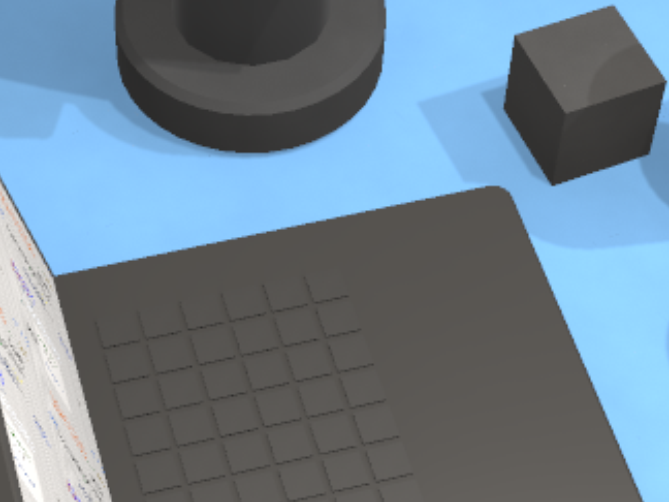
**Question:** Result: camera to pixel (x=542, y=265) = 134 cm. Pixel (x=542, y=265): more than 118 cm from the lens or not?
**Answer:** Yes.

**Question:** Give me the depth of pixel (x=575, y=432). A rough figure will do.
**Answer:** 125 cm.

